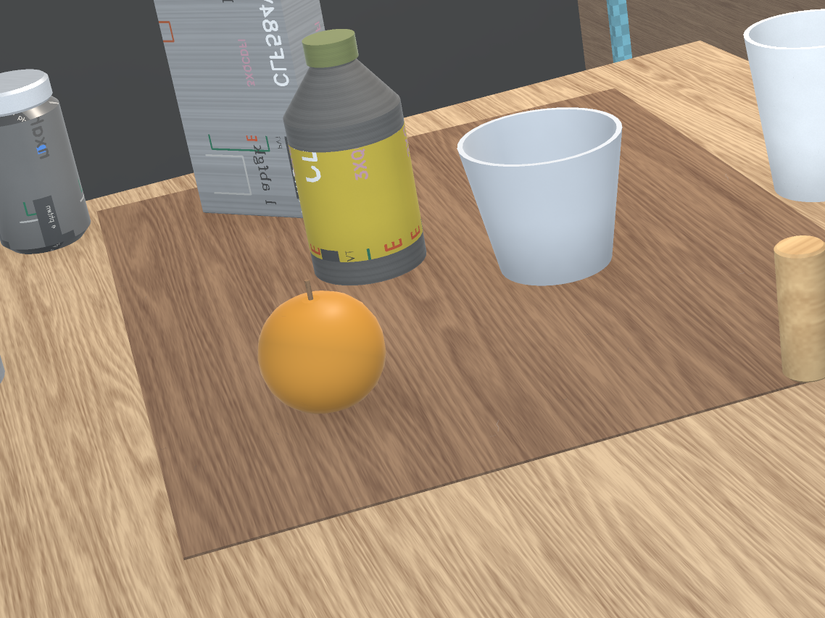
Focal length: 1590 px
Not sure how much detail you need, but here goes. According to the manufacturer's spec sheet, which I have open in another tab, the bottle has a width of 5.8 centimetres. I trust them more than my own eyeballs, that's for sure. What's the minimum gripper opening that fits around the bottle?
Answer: 5.8 centimetres
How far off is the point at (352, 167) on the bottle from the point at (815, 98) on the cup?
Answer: Approx. 23 centimetres
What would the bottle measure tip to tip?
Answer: Approx. 12.6 centimetres
